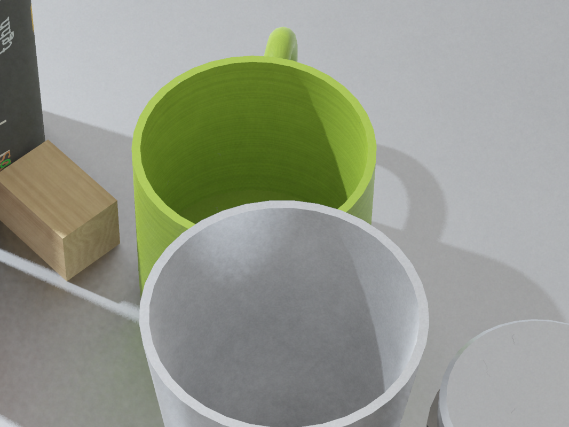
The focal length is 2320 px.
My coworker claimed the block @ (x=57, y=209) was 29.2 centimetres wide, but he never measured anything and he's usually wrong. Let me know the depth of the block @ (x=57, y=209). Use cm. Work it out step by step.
Physical span ≈ 4.9 cm
Endpoints: (9, 165), (105, 253)
Apparent span = √((105 - 9)² + (253 - 165)²) = 130 px
Distance = focal length · physical span / apparent span = 2320 · 4.9 / 130 = 87.4 cm
